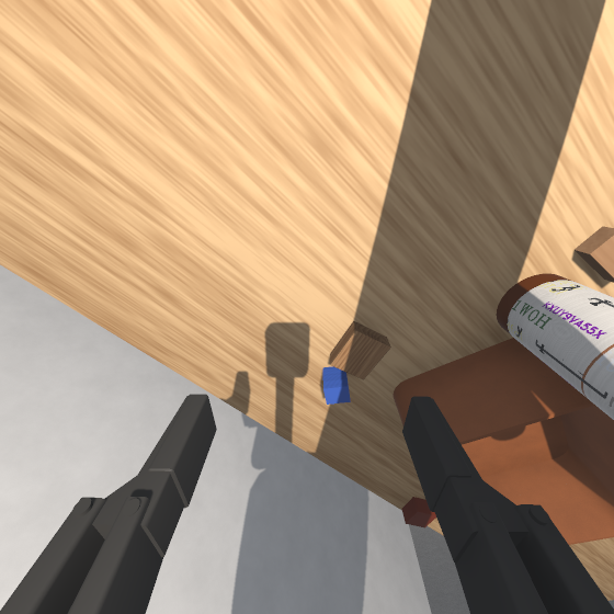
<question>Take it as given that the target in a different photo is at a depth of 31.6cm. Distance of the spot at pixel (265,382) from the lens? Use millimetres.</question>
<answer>277mm</answer>
